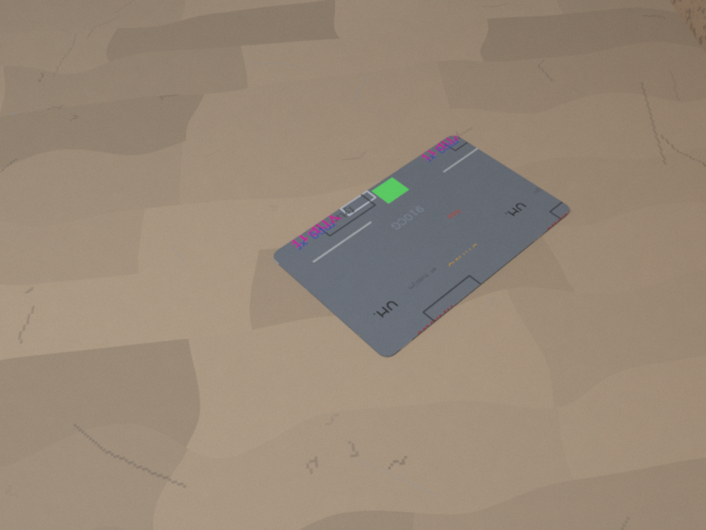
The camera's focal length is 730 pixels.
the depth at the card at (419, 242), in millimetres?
236 mm

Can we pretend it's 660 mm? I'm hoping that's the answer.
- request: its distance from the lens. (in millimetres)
236 mm

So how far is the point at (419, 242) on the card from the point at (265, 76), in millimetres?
109 mm

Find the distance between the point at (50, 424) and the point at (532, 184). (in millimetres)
168 mm

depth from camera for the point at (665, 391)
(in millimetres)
200 mm

